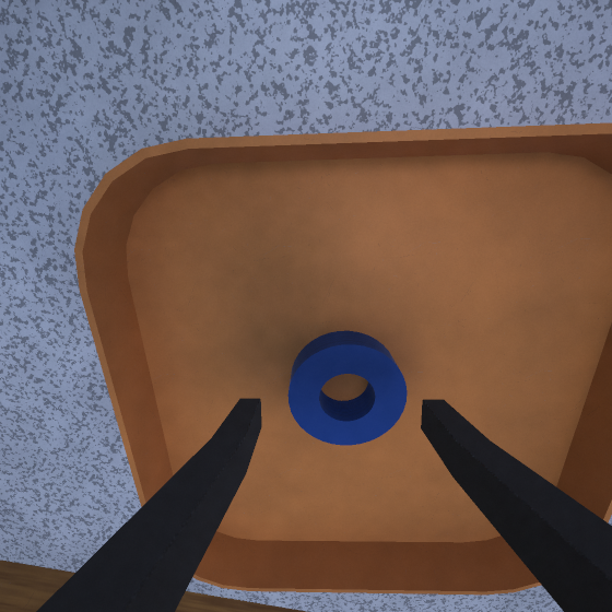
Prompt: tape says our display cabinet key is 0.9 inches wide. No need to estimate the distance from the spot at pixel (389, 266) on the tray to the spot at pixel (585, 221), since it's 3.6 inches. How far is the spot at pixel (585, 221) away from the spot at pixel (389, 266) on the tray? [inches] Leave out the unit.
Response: 3.6

